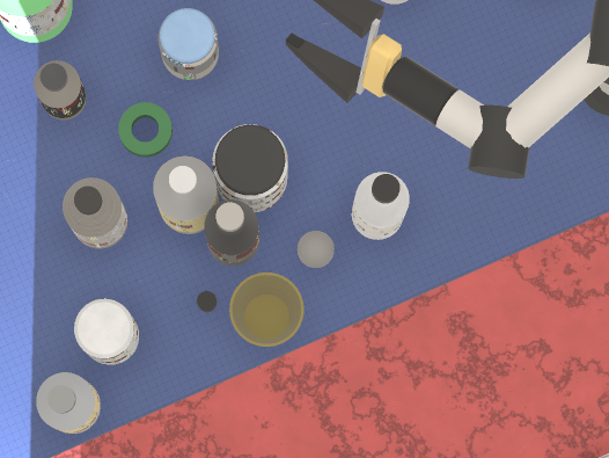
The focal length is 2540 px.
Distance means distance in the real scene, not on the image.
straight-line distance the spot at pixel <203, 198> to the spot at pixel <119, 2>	1 ft.
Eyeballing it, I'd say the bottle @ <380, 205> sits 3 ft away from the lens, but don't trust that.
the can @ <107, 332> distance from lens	9 ft.
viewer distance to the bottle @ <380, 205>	9 ft.
